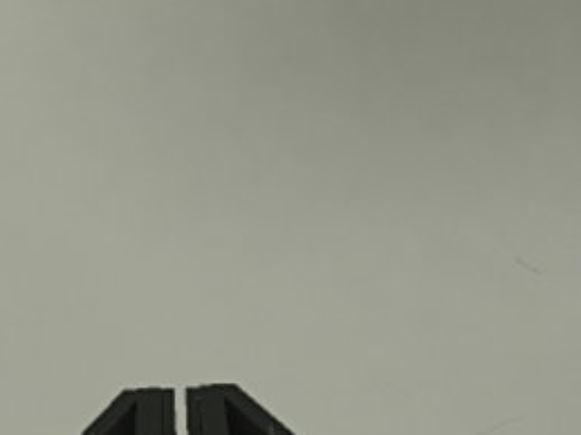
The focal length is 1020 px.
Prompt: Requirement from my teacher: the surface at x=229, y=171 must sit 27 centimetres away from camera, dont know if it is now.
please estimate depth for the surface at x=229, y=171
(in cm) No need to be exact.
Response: About 20 centimetres.

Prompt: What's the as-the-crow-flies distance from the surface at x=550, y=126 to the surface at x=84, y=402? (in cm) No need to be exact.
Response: About 11 centimetres.

